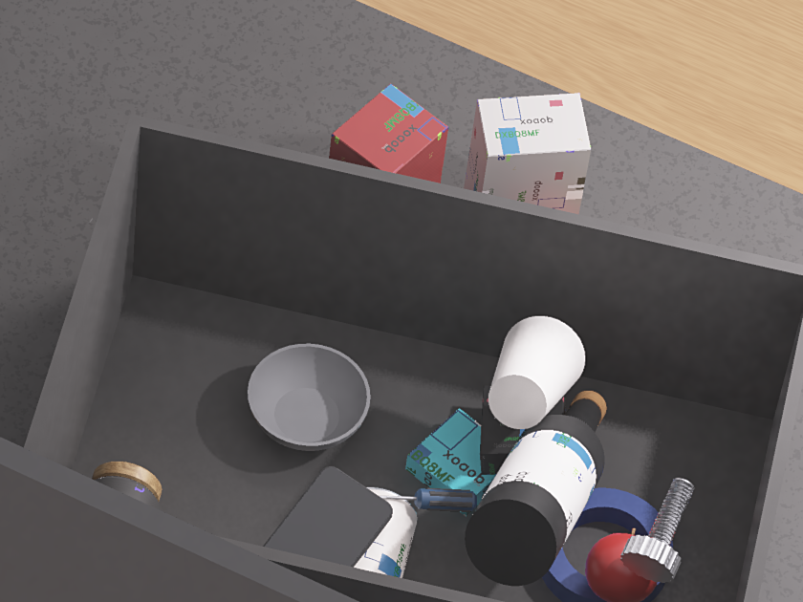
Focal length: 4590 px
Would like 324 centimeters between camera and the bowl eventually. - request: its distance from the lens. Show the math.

True size ≈ 10.4 cm
Opposite edges: (249, 397), (369, 397)
Size in pixels = 369 - 249 = 120 px
Distance from the camera = focal length · true size / size in pixels = 4590 · 10.4 / 120 = 397.8 cm
